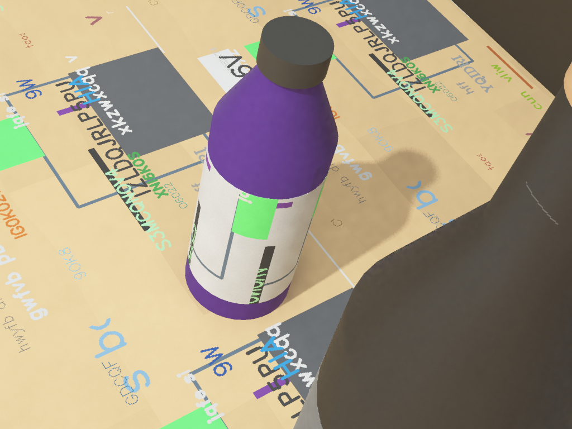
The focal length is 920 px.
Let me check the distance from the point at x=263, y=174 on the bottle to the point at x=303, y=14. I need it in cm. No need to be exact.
approx. 29 cm
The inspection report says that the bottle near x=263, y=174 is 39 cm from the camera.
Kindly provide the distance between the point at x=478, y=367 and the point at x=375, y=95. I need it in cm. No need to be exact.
approx. 40 cm
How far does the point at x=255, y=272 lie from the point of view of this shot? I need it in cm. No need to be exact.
approx. 44 cm
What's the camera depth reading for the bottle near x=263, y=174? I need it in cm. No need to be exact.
39 cm
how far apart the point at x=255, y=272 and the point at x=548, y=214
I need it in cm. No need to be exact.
approx. 26 cm
